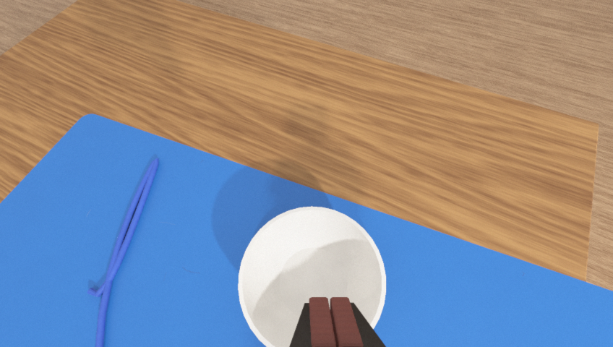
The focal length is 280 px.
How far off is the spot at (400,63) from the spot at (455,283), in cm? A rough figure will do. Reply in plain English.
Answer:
~156 centimetres
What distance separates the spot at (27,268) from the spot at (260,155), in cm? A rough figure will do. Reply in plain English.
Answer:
It's about 24 centimetres.
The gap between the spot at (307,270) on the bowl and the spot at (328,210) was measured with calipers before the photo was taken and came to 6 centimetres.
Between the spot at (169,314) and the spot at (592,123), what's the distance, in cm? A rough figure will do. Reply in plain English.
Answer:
It comes to 47 centimetres.
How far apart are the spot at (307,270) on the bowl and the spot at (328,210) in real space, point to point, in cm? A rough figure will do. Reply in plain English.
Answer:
You said it's 6 centimetres.
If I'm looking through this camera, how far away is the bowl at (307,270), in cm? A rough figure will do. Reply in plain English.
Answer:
25 centimetres.
